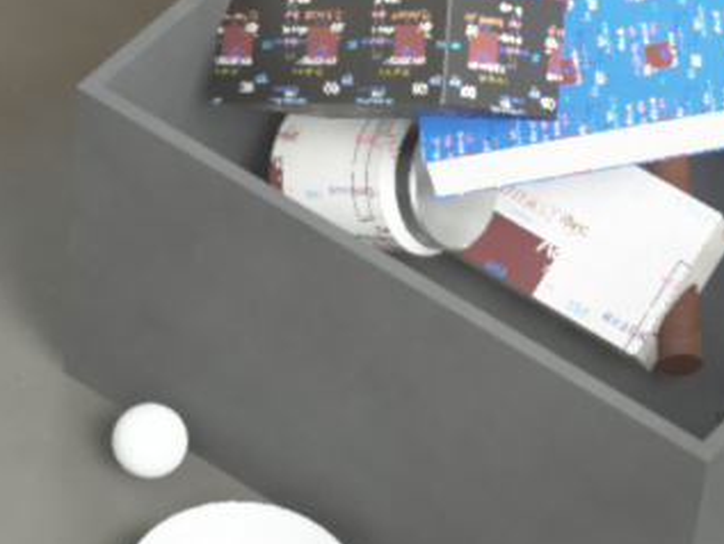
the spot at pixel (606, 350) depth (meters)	3
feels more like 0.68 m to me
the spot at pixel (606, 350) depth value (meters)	3
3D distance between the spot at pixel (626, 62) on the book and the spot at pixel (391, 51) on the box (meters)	0.14
